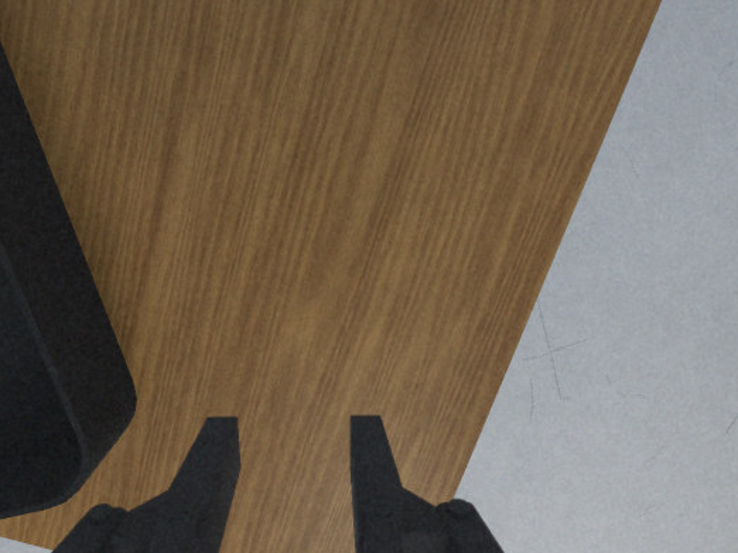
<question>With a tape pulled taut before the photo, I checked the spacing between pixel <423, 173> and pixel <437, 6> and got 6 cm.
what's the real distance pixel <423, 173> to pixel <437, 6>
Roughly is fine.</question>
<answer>6 cm.</answer>
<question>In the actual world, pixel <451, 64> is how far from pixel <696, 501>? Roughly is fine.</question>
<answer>23 cm.</answer>
